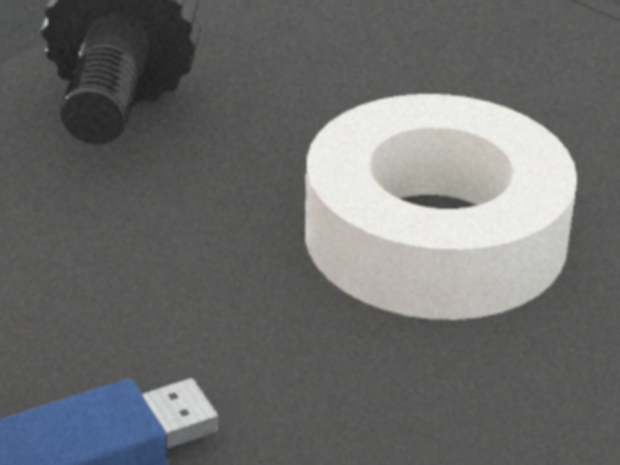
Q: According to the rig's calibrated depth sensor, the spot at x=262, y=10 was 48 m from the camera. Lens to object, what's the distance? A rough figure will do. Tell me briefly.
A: That 48 m doesn't fit this picture. I'd estimate 48 cm.
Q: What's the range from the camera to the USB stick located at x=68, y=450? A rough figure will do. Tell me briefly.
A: Its depth is about 33 cm.
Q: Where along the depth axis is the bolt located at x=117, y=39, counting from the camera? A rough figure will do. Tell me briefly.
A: 42 cm from the camera.
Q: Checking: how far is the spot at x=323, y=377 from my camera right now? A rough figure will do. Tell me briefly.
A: It's 37 cm away.
